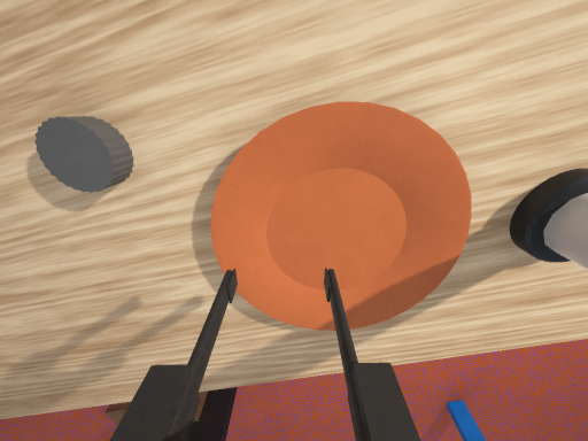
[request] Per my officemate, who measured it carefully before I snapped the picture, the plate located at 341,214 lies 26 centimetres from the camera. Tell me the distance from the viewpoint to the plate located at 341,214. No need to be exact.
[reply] 26 centimetres.
